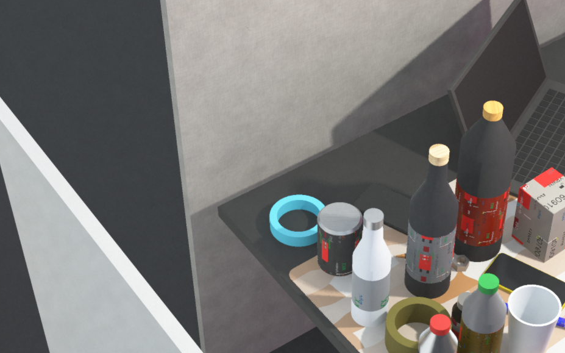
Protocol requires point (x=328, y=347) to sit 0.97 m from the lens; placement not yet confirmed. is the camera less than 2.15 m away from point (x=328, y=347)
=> No.
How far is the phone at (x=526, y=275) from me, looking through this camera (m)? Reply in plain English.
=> 2.04 m, roughly.
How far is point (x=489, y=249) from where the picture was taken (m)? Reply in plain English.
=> Roughly 2.05 m.
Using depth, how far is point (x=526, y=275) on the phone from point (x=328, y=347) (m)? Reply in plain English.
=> Roughly 0.81 m in a straight line.
